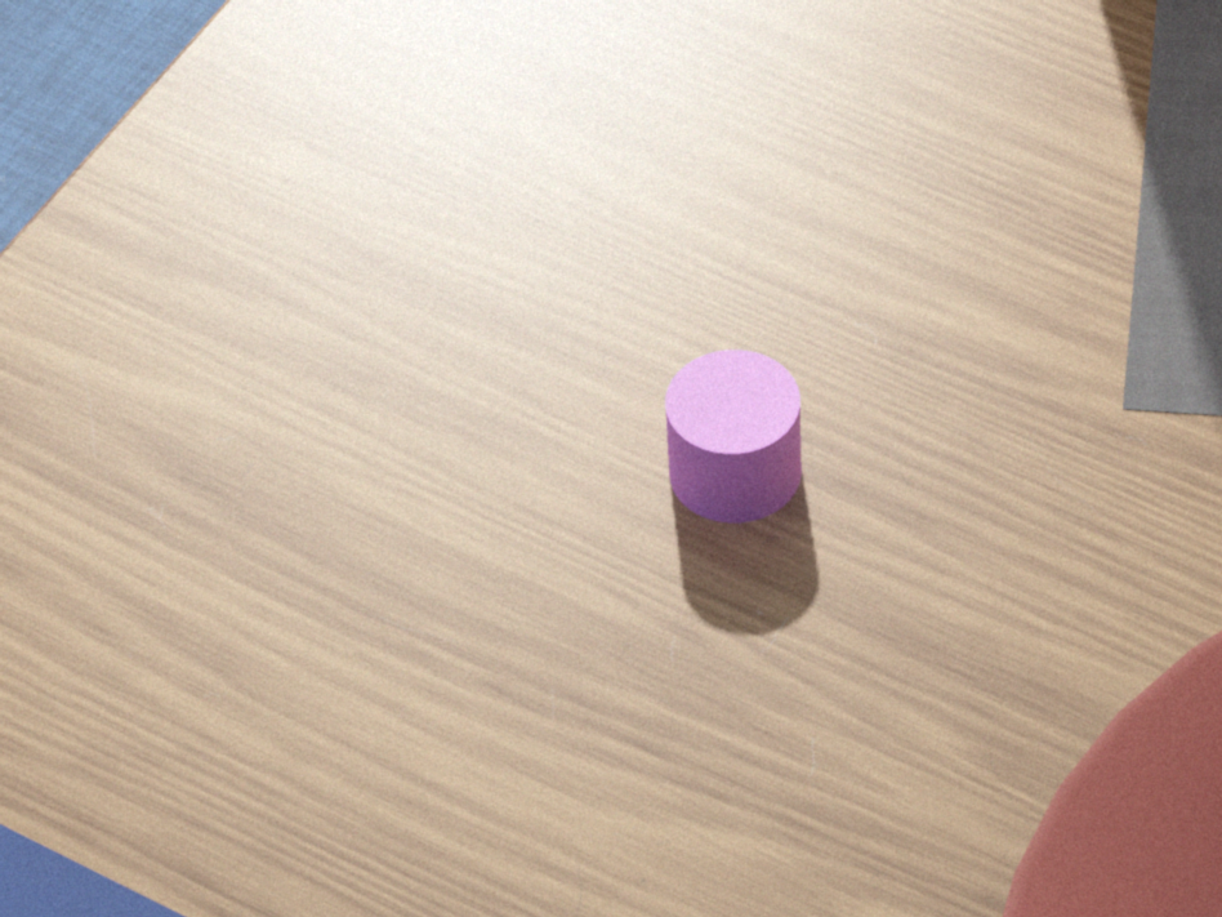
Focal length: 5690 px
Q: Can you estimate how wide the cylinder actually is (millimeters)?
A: 24
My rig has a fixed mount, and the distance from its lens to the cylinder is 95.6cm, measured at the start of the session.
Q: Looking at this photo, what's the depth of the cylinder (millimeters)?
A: 956
